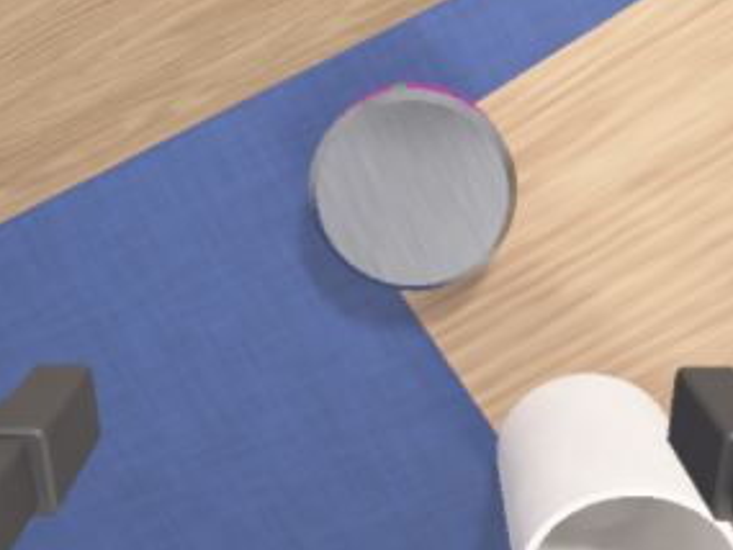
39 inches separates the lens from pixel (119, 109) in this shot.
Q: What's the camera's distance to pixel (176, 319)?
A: The distance from the camera to pixel (176, 319) is 14 inches.
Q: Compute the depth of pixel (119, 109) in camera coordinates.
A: Pixel (119, 109) is at a depth of 39 inches.
